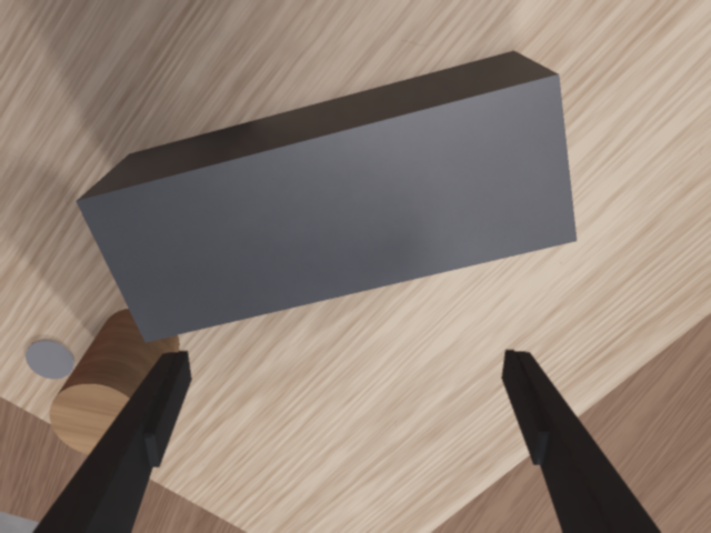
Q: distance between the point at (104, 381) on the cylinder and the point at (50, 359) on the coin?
Estimated: 7.3 cm.
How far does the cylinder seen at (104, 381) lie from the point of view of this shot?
The depth is 22.5 cm.
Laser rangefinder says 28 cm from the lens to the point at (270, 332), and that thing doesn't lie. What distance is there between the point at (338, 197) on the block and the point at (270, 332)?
It comes to 10.5 cm.
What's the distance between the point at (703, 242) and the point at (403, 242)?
14.6 cm
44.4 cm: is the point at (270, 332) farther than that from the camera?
no
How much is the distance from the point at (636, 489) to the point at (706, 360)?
8.4 cm
